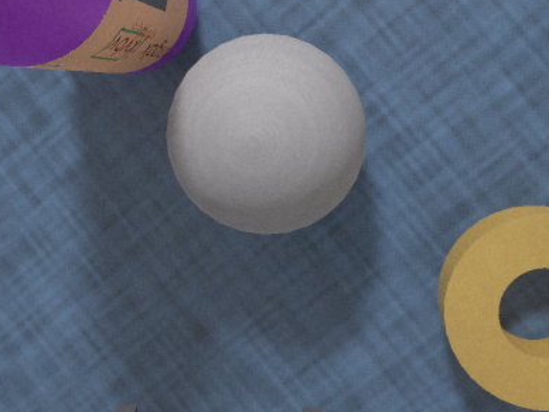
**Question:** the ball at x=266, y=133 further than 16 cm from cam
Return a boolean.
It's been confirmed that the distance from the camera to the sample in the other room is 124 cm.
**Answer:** true

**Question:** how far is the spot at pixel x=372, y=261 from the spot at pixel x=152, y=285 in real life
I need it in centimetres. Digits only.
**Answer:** 9

